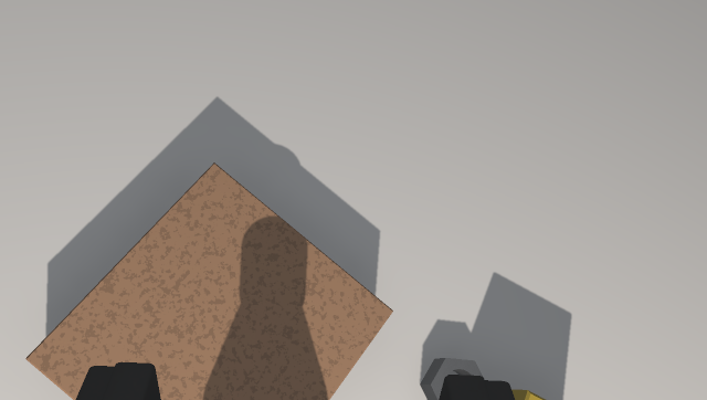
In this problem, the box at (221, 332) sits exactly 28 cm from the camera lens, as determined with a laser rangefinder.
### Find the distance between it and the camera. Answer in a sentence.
The range from the camera to the box at (221, 332) is 28 cm.

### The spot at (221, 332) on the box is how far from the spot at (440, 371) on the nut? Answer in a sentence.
The Euclidean distance from the spot at (440, 371) on the nut to the spot at (221, 332) on the box measures 13 cm.

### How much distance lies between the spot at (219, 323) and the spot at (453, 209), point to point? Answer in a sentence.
A string stretched from the spot at (219, 323) to the spot at (453, 209) would measure 17.7 cm.

